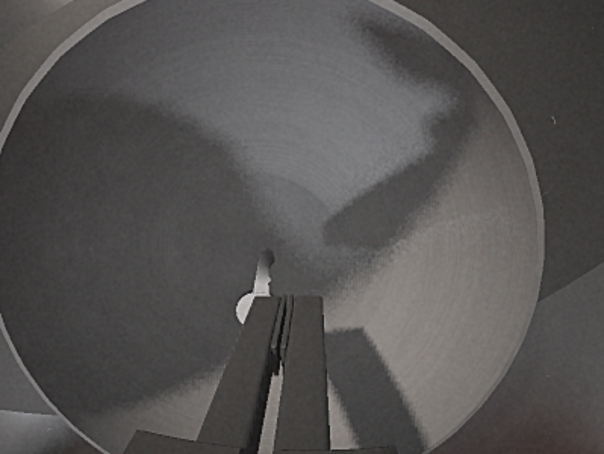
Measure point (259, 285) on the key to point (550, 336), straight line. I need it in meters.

About 0.209 metres

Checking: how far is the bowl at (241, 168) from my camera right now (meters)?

About 0.121 metres

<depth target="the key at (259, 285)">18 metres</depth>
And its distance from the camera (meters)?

Roughly 0.133 metres. The 18 metres figure must have the wrong number or unit.

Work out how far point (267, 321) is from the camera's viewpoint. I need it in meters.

About 0.094 metres

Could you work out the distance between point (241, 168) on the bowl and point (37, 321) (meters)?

About 0.098 metres

